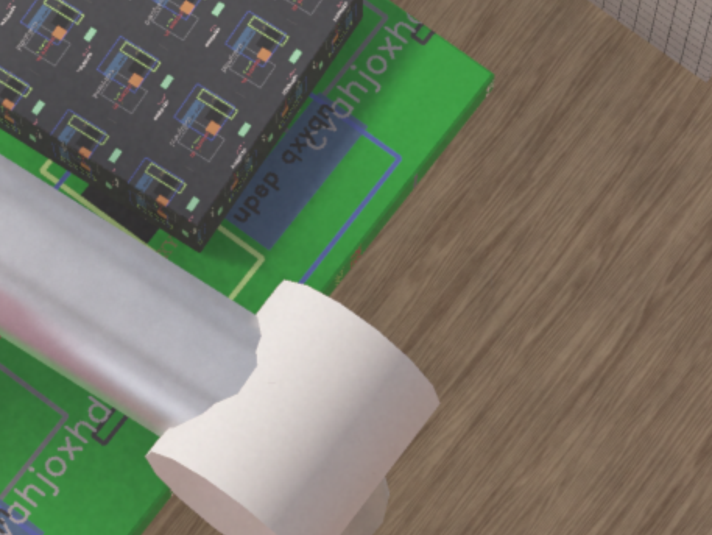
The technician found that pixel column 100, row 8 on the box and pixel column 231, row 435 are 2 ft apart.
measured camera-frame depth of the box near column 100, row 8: 9.2 ft
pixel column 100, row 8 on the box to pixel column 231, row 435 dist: 2 ft
